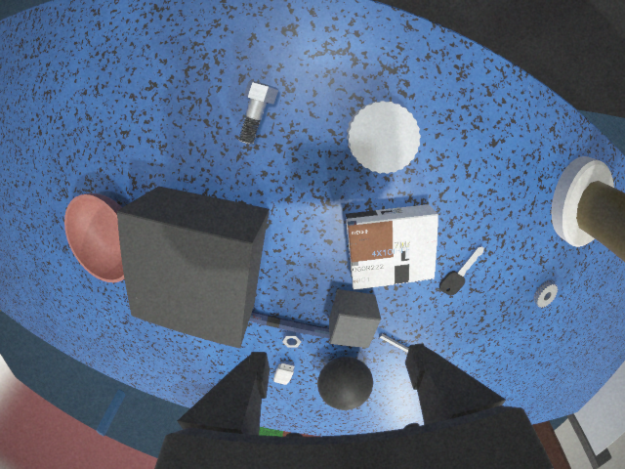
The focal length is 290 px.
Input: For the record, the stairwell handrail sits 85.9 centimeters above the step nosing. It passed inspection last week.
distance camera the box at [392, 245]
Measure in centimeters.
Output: about 20.1 centimeters
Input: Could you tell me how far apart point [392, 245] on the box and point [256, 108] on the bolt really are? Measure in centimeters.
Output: about 13.3 centimeters
